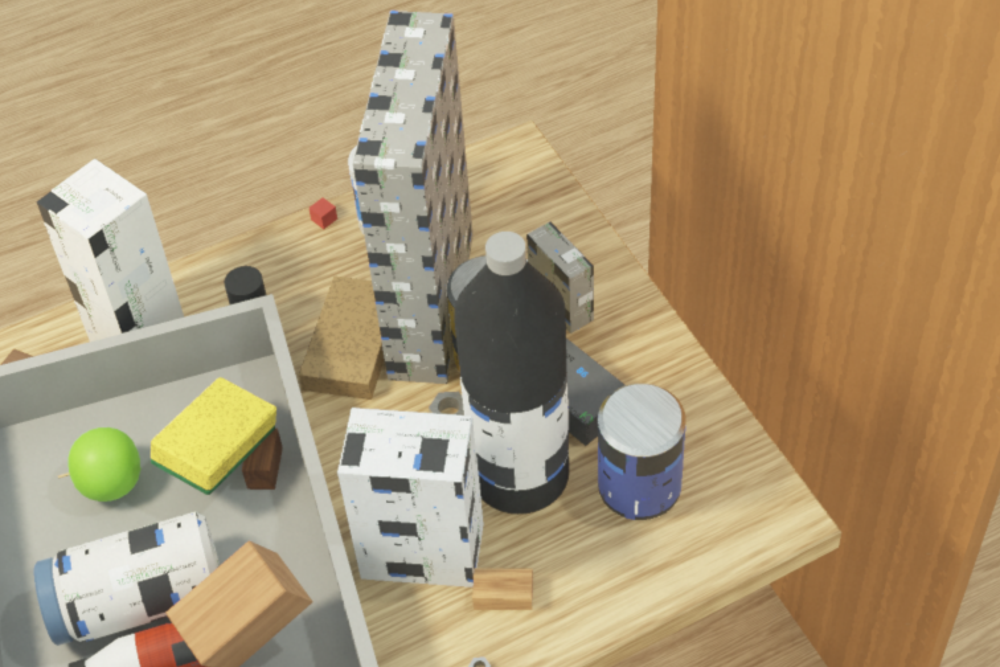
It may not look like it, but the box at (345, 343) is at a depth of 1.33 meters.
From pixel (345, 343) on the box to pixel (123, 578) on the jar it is 0.27 meters.
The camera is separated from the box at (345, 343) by 1.33 meters.
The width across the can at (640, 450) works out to 0.06 meters.
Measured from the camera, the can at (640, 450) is 1.18 meters away.
